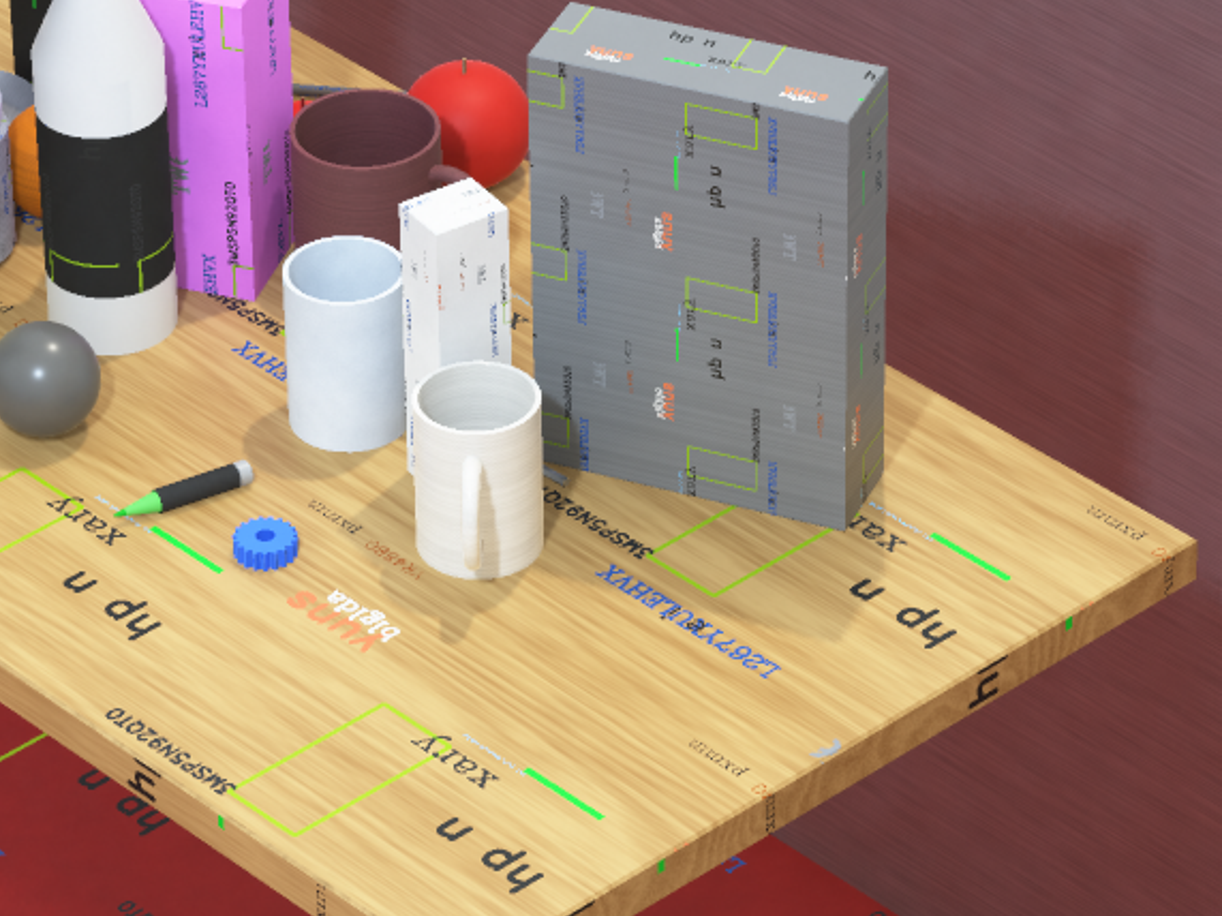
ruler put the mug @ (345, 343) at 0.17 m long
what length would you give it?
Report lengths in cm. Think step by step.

True size = 17.0 cm (from the question)
There's nothing to calculate: the length is 17.0 cm.
